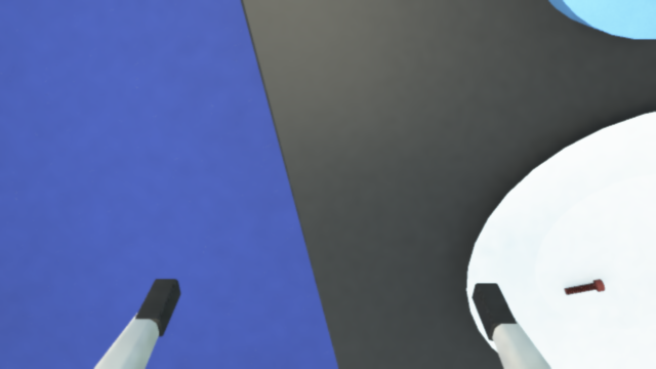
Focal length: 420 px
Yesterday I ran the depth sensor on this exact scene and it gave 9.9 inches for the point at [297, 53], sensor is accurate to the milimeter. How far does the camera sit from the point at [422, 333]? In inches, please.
~13.8 inches
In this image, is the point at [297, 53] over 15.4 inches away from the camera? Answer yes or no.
No
